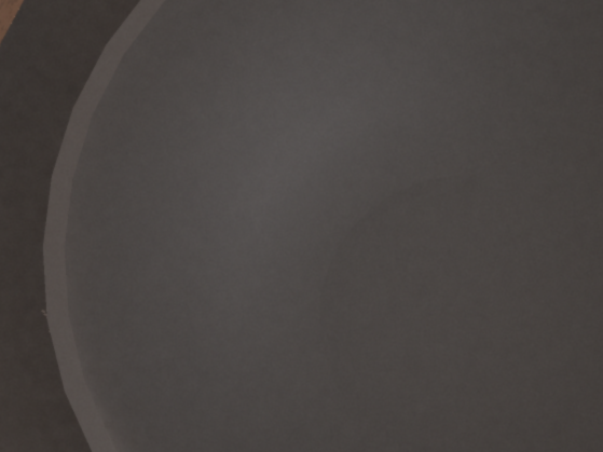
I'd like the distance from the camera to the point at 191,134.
0.359 m
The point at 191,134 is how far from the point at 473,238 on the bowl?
0.049 m
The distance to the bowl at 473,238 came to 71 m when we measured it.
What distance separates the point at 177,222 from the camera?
0.359 m
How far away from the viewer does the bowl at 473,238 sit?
71 m can't be right. It looks like about 0.37 m.
